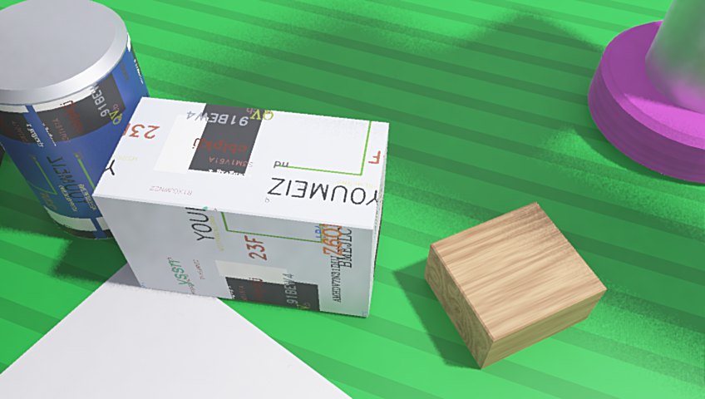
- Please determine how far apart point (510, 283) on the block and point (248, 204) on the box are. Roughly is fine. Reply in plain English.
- The distance is about 5 in.
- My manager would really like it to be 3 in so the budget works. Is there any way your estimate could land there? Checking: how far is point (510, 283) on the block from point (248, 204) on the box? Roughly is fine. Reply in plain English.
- Around 5 in.
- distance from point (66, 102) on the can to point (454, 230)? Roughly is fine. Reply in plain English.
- Around 8 in.
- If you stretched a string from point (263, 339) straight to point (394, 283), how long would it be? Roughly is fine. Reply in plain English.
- I'd say 3 in.
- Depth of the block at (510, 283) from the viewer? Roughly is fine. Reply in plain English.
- Estimated at 11 in.
